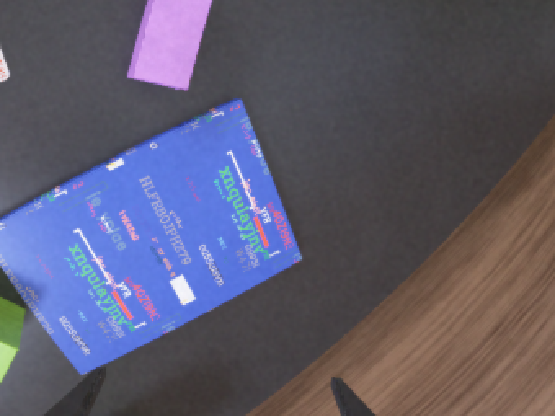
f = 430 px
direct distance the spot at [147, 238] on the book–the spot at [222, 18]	0.15 m
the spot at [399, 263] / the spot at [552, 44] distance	0.31 m
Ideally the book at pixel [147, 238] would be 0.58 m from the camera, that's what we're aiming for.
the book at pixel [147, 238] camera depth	0.27 m
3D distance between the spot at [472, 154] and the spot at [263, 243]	0.22 m
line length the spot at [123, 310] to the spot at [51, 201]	0.09 m
